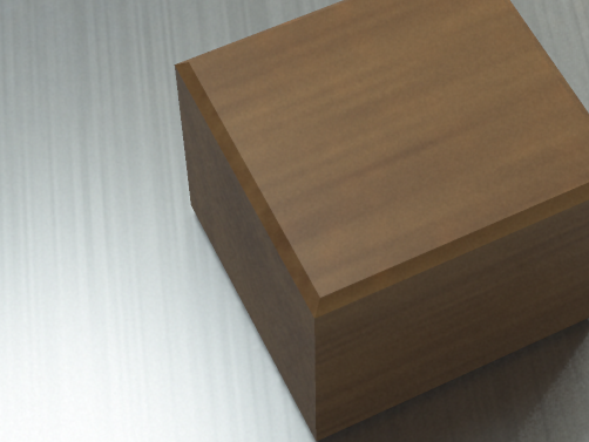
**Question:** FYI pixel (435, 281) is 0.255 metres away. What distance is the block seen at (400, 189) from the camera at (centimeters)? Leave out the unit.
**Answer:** 25.6

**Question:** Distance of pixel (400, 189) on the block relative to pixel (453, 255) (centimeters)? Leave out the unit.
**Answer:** 1.2

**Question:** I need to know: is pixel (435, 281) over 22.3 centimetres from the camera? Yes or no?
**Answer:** yes

